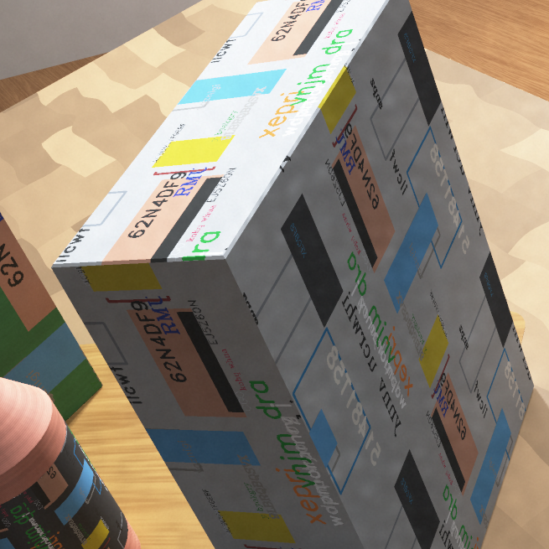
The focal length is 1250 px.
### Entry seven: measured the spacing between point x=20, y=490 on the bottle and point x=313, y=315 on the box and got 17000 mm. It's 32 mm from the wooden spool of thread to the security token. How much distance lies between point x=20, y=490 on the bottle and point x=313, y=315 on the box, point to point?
Roughly 187 mm. The 17000 mm figure must have the wrong number or unit.

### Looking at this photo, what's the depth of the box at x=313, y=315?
396 mm

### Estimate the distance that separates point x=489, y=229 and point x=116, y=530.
267 mm

